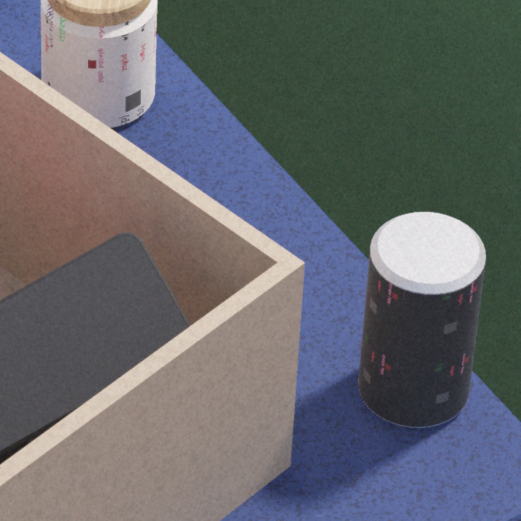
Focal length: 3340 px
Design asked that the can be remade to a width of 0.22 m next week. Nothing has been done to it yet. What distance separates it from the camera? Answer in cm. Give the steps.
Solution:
Actual span: about 6.5 cm
Edge pixels: (364, 314), (477, 325)
Span in pixels = sqrt((477 - 364)^2 + (325 - 314)^2) = 114 px
Distance = focal length * actual span / span in pixels = 3340 * 6.5 / 114 = 190.4 cm
